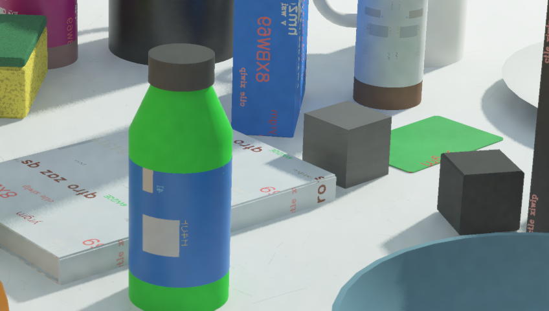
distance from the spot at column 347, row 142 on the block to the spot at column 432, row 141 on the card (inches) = 4
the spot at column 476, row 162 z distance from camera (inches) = 34
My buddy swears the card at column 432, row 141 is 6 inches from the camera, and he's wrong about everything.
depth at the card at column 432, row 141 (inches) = 39
